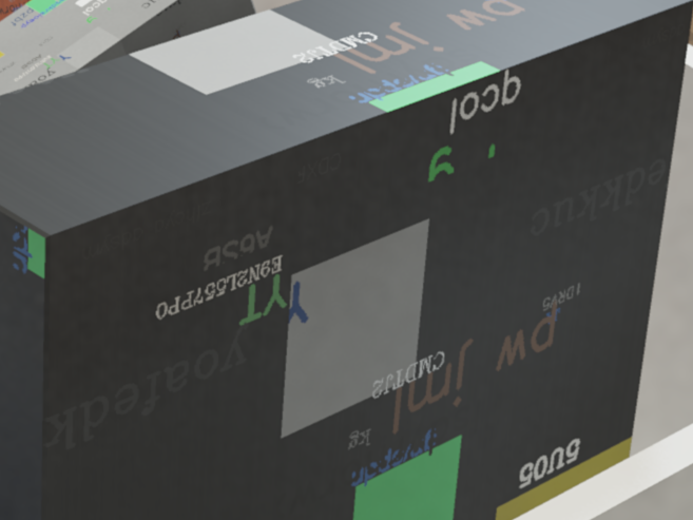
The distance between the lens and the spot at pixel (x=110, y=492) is 22 inches.
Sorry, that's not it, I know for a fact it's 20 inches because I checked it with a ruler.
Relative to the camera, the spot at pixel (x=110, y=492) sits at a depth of 20 inches.
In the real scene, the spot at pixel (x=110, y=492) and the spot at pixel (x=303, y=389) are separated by 2 inches, point to point.
